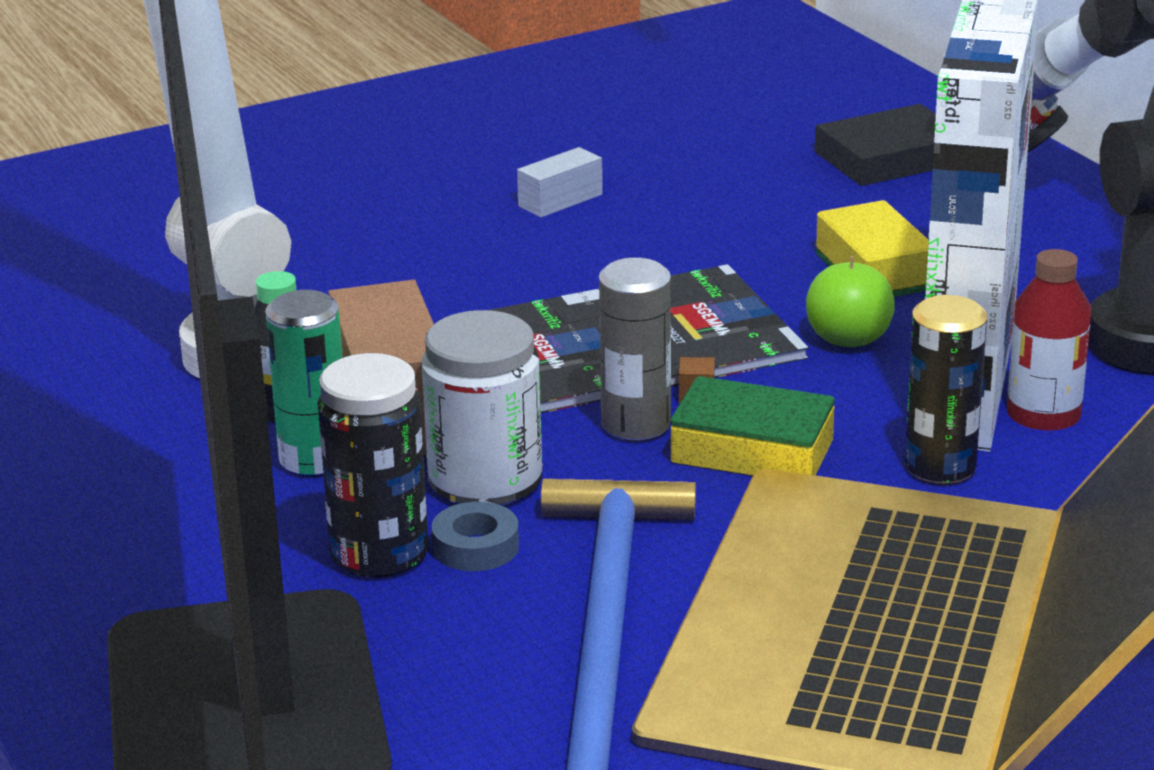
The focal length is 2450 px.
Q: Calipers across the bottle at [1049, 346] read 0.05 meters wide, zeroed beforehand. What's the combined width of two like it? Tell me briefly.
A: That would be 0.1 meters.
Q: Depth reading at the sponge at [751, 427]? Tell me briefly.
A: The sponge at [751, 427] sits 1.63 meters from the camera.
